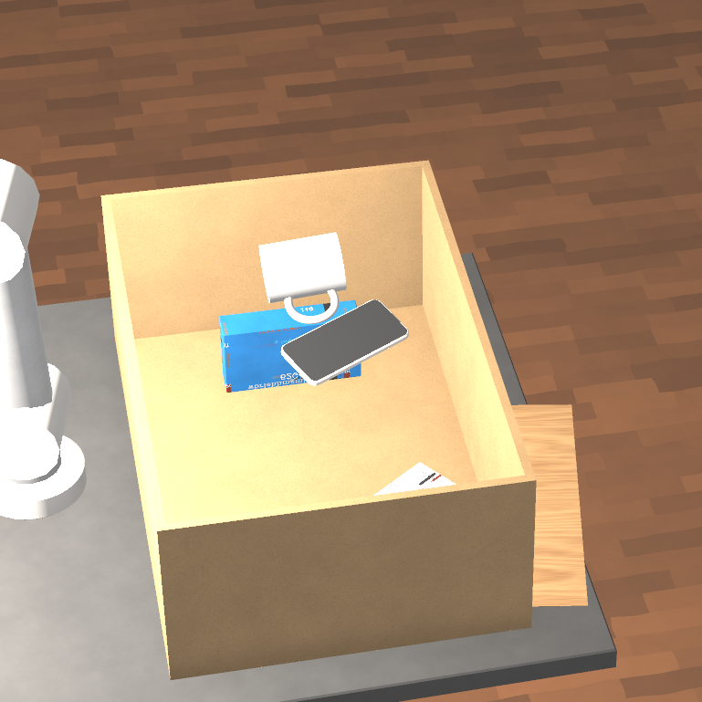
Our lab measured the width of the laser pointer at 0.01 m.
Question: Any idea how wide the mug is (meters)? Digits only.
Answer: 0.1

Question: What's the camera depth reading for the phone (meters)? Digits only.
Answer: 3.14

